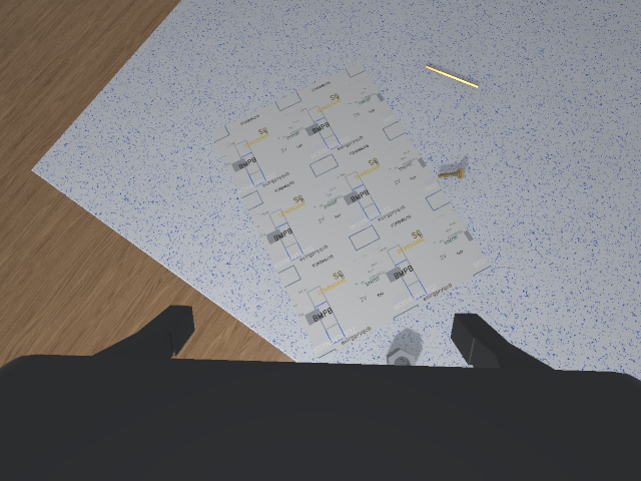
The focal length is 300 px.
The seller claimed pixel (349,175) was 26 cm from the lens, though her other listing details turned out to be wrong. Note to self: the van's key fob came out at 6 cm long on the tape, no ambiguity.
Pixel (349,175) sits 35 cm from the camera.
